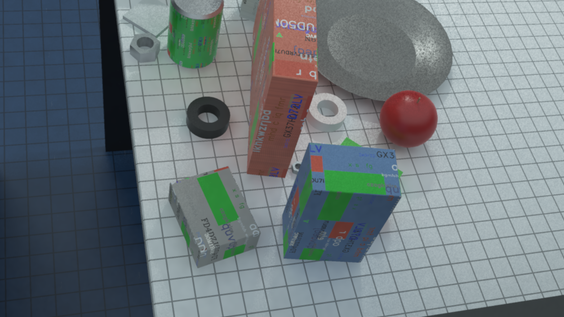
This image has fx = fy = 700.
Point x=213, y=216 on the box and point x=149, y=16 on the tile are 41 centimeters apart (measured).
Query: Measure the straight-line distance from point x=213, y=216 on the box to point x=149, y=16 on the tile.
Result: 41 centimeters
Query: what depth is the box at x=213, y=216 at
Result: Approximately 92 centimeters
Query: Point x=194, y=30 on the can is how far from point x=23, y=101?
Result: Approximately 133 centimeters
